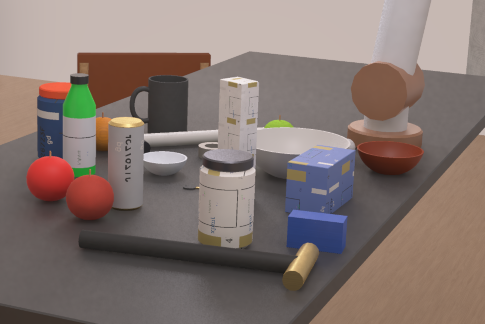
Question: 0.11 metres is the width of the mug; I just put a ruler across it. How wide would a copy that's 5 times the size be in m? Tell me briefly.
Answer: That would be 0.55 metres.

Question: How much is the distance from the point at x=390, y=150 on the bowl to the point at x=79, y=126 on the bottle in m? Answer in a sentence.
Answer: As the crow flies, the point at x=390, y=150 on the bowl to the point at x=79, y=126 on the bottle is 0.56 metres.

